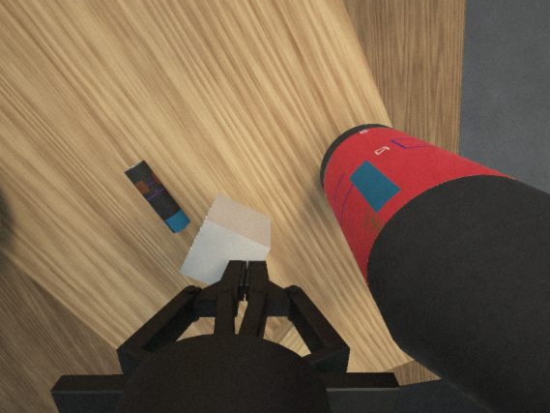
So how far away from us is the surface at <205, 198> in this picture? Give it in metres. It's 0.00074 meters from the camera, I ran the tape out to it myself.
0.00074 meters can't be right. It looks like about 0.202 meters.
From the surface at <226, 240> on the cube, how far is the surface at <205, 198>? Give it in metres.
The distance is about 0.047 meters.
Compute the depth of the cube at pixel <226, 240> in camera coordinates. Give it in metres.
0.168 meters from the camera.
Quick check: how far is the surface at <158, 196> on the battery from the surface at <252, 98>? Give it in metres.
Looks like 0.086 meters.
